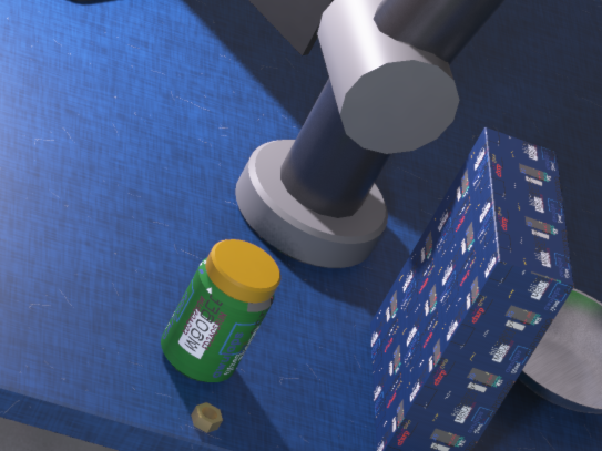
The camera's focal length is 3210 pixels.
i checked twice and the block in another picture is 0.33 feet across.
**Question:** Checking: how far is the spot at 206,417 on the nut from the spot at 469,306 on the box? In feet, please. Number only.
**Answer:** 0.7

